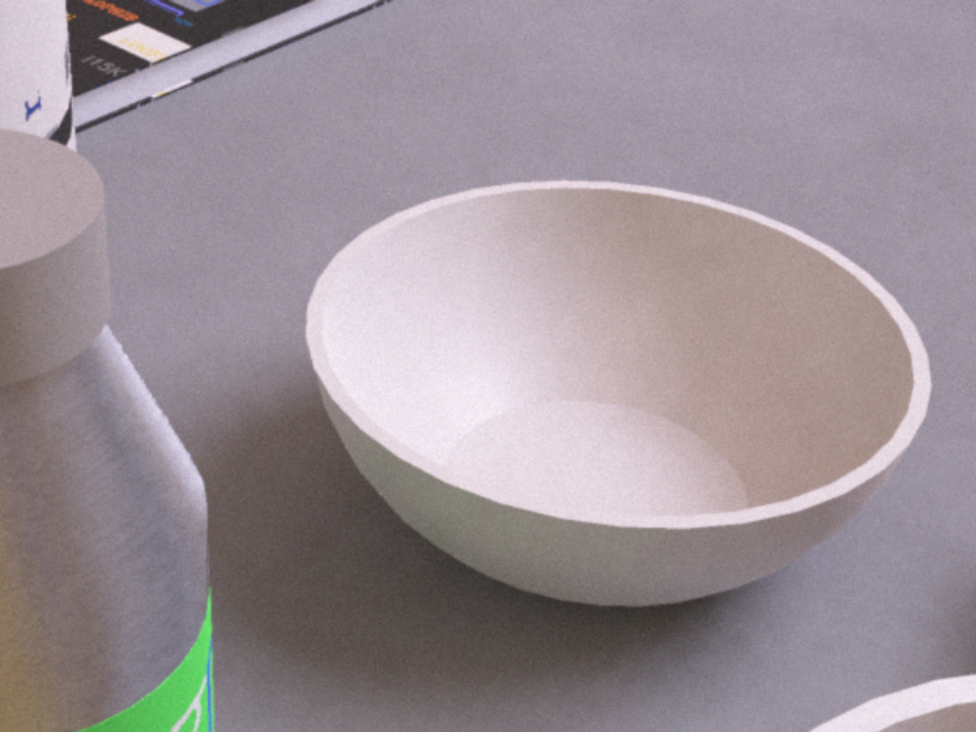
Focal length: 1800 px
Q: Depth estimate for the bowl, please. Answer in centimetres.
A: The depth is 37.6 cm.
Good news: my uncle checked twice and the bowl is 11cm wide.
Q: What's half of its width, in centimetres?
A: That comes to 5.5 cm.
